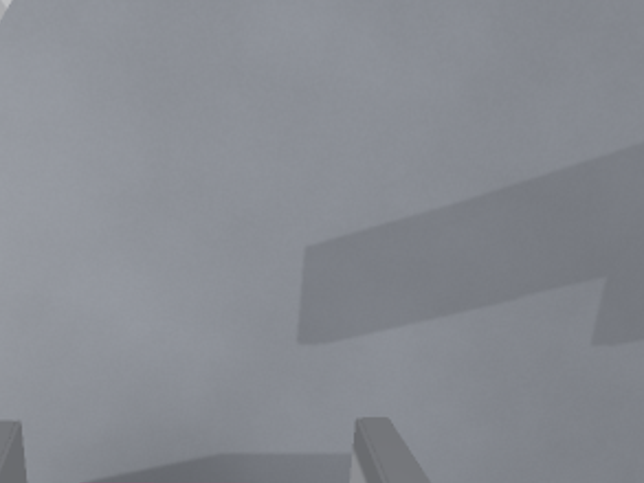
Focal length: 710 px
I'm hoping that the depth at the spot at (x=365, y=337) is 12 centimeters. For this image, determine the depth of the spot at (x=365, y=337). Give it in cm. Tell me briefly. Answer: Around 17.4 centimeters.
